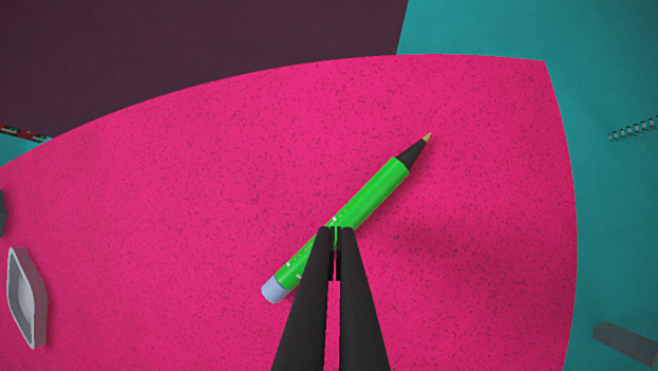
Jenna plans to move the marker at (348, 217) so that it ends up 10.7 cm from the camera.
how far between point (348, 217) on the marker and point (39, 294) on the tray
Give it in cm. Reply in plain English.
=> The direct distance between point (348, 217) on the marker and point (39, 294) on the tray works out to 32.9 cm.
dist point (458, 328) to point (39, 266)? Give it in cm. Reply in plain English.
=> As the crow flies, point (458, 328) to point (39, 266) is 39.3 cm.
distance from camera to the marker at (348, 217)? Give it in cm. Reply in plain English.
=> Measured from the camera, the marker at (348, 217) is 13.3 cm away.
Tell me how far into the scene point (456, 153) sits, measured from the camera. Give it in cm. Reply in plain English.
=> The range from the camera to point (456, 153) is 14.3 cm.
